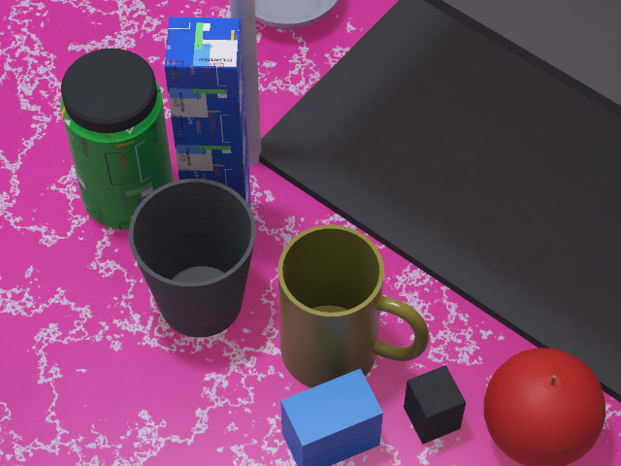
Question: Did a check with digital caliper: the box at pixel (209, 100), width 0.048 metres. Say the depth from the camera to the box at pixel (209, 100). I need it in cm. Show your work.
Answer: Actual size = 4.8 cm (your figure)
Opposite edges: (171, 114), (245, 110)
Size in pixels = sqrt((245 - 171)^2 + (114 - 110)^2) = 74 px
Focal length: about 1470 px
Depth = focal length * actual size / size in pixels = 1470 * 4.8 / 74 = 95.4 cm
